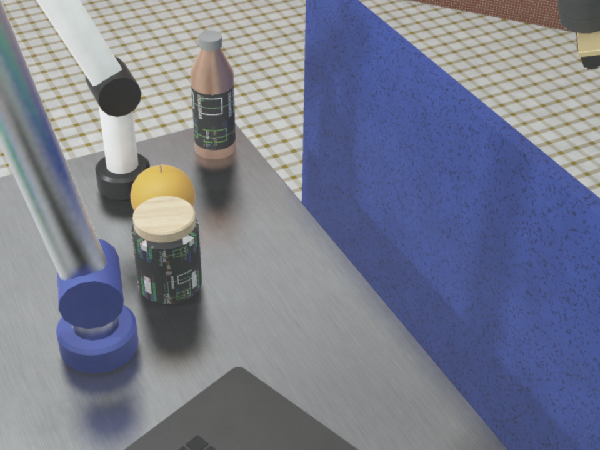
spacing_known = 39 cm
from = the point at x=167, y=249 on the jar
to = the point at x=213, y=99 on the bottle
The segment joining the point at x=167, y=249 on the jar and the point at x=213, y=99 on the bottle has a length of 39 cm.
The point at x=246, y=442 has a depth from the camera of 129 cm.
